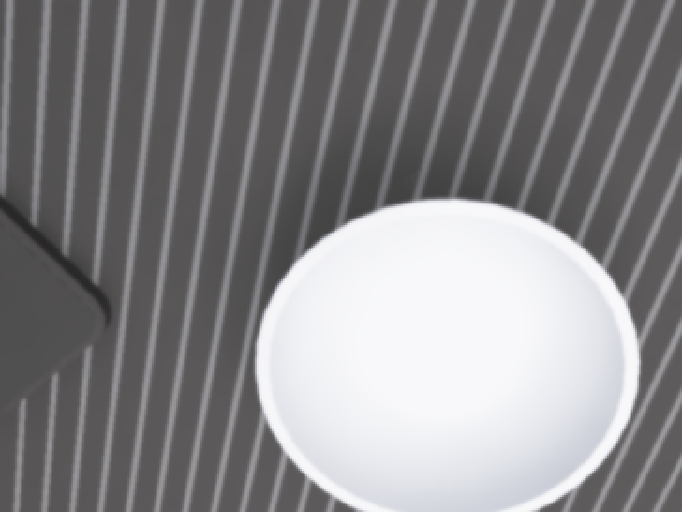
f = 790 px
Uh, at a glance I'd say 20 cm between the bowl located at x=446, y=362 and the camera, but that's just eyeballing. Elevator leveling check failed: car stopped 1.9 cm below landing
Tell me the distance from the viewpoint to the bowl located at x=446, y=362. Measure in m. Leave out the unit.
0.22

